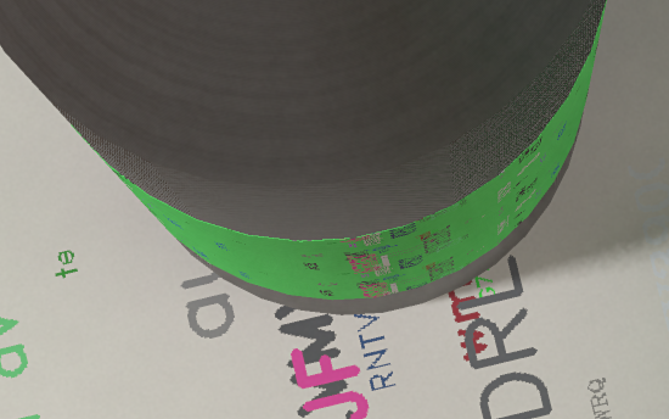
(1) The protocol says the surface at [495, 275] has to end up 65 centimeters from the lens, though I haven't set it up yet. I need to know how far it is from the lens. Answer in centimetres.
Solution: 70 centimeters.
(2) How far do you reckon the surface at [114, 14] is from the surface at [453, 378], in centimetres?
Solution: Straight line: 26 centimeters.
